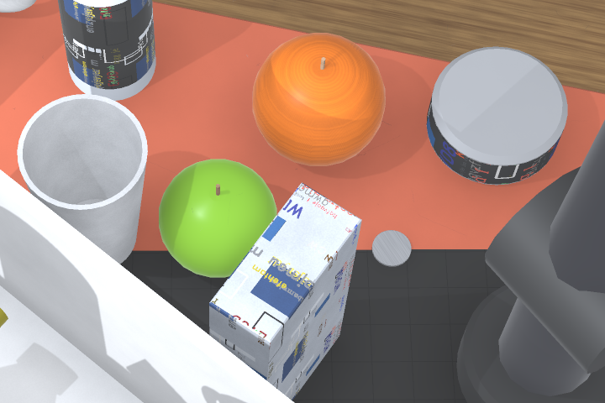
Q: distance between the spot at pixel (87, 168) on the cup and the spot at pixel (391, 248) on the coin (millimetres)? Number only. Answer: 196
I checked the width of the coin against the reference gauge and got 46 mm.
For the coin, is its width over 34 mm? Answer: Yes
